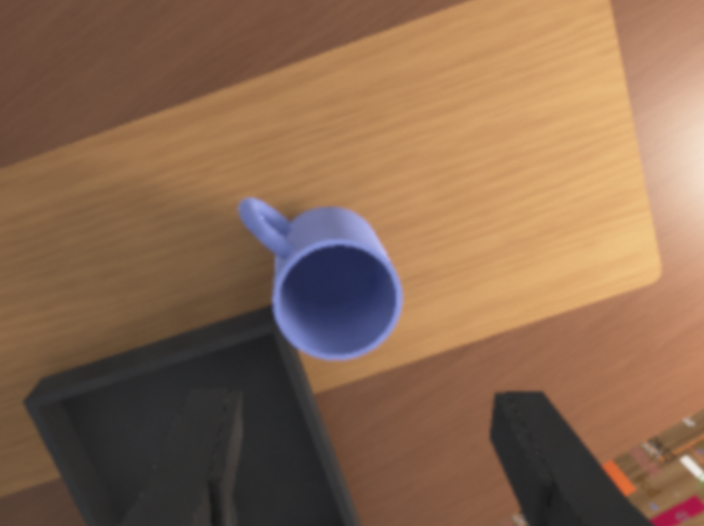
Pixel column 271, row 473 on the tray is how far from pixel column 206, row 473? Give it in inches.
15.2
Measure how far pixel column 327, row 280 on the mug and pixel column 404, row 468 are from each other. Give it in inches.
6.4
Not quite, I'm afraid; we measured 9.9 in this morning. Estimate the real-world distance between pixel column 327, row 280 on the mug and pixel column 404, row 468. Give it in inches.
9.9
